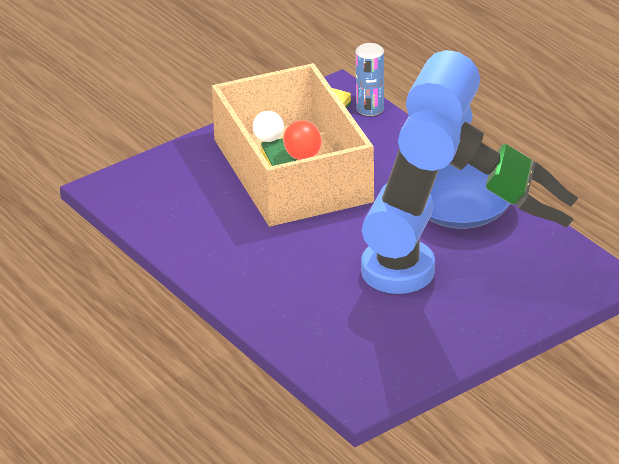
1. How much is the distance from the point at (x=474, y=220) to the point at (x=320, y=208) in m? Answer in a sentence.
Taking depth into account, the point at (x=474, y=220) and the point at (x=320, y=208) are 0.27 metres apart.
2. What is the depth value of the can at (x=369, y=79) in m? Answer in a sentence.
The distance between the lens and the can at (x=369, y=79) is 4.79 metres.
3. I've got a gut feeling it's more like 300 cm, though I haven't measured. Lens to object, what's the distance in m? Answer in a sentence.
The z-distance from the camera to the can at (x=369, y=79) is 4.79 metres.
